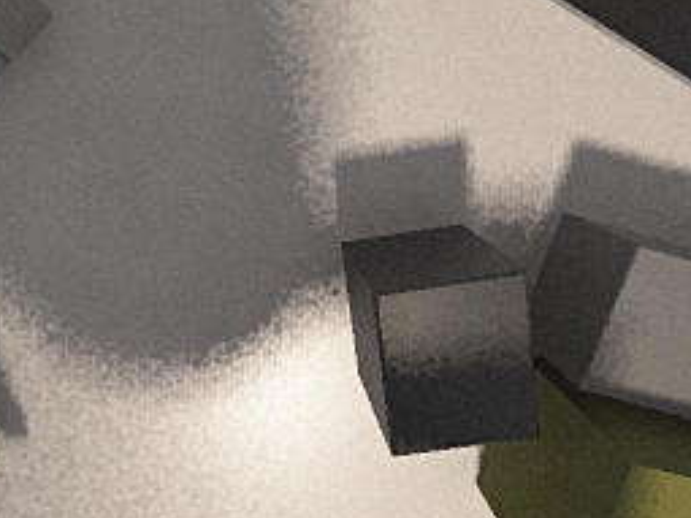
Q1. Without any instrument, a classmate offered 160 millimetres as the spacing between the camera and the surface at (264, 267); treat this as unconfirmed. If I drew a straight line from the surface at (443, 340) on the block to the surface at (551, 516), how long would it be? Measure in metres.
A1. Approx. 0.048 metres.

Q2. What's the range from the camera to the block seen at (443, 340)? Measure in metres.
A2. Approx. 0.138 metres.

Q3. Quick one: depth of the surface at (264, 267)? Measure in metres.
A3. Approx. 0.17 metres.

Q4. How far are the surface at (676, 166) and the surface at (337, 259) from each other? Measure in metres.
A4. Approx. 0.08 metres.

